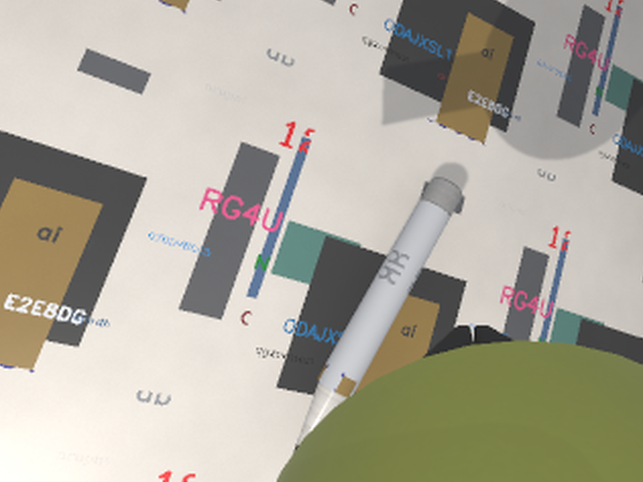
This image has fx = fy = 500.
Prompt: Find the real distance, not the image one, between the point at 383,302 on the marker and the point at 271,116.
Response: Around 99 mm.

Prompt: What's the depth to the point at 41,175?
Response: Around 221 mm.

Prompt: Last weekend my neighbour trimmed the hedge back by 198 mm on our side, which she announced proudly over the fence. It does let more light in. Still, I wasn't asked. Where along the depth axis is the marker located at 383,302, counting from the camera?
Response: Around 228 mm.

